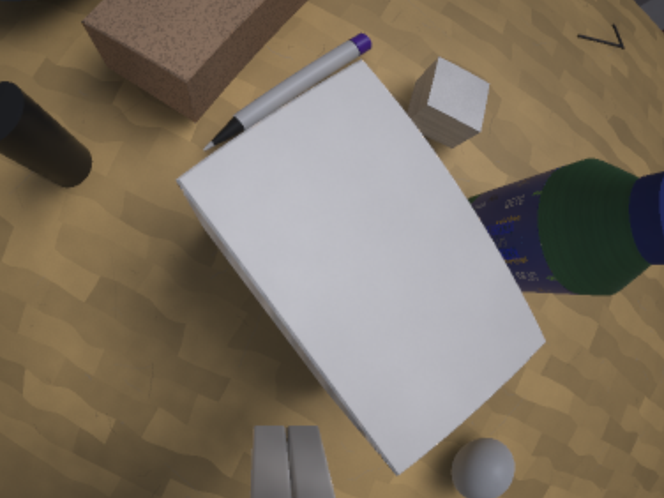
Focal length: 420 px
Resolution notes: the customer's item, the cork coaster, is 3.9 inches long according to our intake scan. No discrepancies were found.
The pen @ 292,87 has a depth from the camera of 7.7 inches.
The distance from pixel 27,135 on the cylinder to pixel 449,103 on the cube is 7.1 inches.
